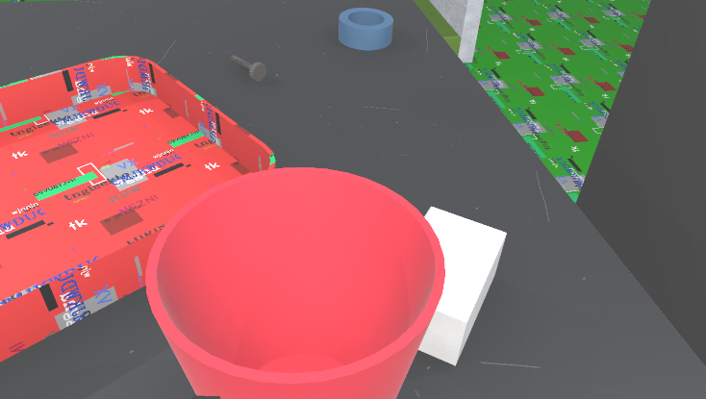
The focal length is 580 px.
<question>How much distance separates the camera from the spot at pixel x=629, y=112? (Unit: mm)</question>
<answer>768</answer>
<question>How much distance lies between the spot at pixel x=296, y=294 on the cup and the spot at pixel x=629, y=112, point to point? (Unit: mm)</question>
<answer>678</answer>
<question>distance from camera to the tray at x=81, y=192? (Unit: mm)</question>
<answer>336</answer>
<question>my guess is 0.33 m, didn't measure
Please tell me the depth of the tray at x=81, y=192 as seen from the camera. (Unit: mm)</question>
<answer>336</answer>
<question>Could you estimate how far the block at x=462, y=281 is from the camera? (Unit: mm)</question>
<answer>256</answer>
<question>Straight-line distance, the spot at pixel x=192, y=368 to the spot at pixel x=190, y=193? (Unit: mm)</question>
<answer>195</answer>
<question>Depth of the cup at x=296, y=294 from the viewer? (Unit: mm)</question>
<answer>240</answer>
